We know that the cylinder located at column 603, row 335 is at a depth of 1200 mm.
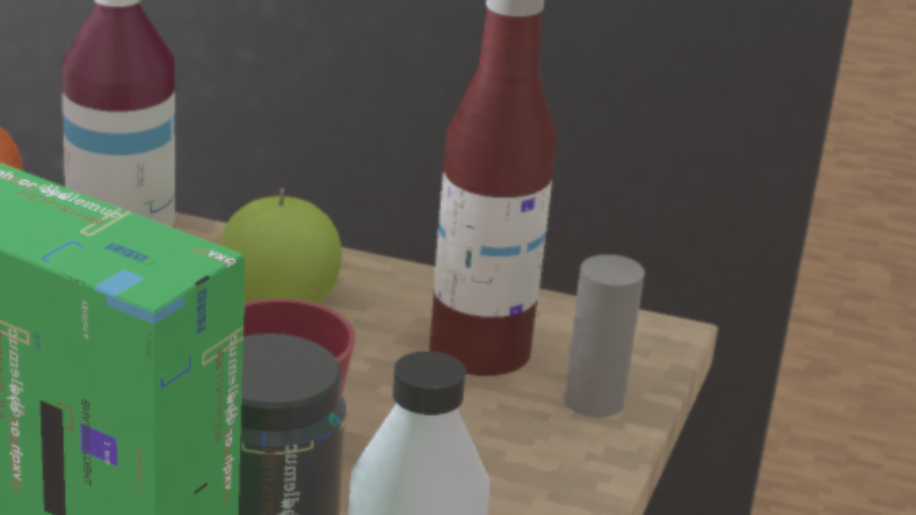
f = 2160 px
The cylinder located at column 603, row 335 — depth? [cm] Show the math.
Distance ~ 120.0 cm (your figure)
So the depth is 120.0 cm.
